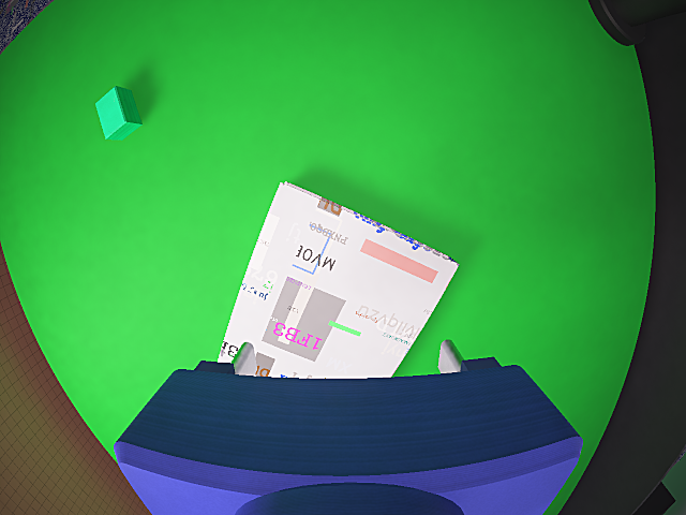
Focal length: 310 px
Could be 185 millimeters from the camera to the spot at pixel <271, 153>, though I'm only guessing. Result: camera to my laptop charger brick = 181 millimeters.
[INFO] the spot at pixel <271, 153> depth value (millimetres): 222
